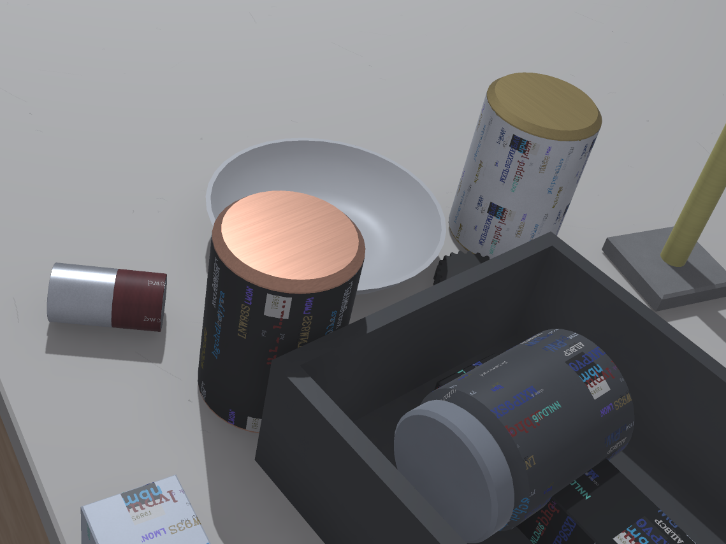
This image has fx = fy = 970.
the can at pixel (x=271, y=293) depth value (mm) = 440
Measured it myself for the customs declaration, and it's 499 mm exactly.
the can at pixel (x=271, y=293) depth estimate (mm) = 499
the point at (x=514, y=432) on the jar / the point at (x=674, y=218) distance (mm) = 400
